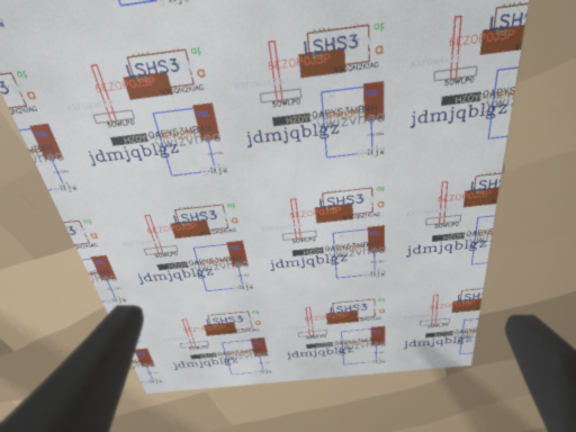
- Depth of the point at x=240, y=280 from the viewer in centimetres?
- 23.4 centimetres
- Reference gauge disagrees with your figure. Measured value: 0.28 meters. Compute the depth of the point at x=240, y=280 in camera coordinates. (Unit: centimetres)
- 28 centimetres
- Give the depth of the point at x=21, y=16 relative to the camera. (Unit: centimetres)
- 19.5 centimetres
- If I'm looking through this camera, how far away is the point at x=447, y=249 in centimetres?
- 26.8 centimetres
